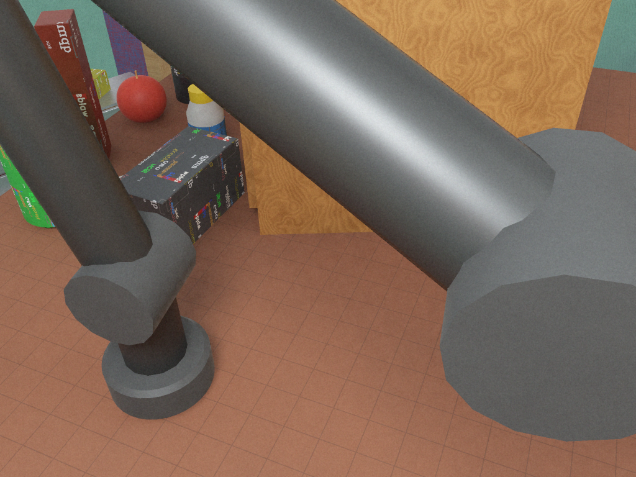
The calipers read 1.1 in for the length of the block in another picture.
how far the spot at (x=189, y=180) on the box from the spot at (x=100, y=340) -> 6.7 in
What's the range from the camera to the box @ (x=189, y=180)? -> 23 in
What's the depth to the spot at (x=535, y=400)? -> 6.5 in
